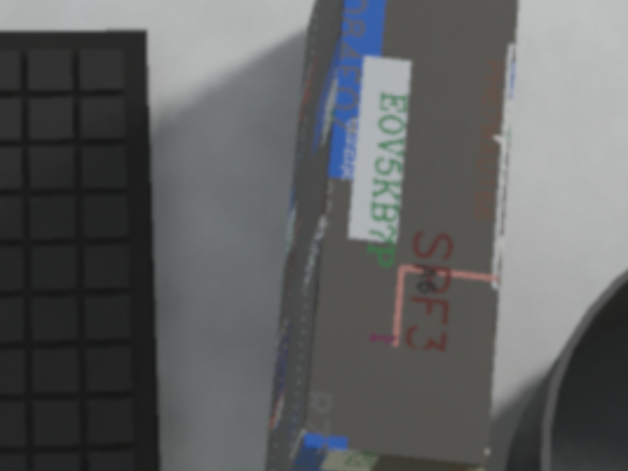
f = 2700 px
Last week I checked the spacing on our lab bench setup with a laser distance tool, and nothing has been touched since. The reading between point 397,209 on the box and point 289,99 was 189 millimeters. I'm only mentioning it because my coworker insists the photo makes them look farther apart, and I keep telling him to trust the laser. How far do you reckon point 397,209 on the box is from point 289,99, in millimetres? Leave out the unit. 189
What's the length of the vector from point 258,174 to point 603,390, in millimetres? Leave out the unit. 151
